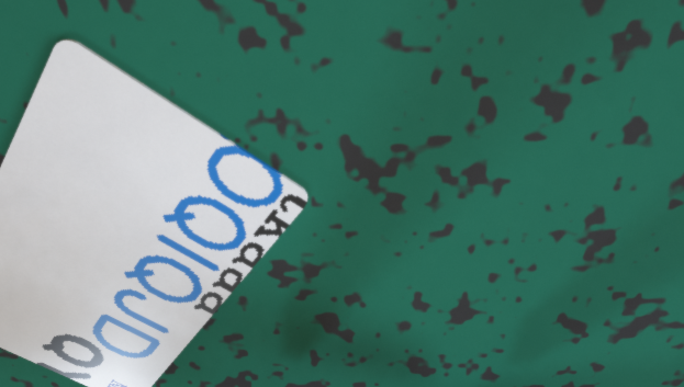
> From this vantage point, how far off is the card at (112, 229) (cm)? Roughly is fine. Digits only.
11
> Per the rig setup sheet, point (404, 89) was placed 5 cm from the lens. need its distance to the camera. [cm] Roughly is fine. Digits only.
5
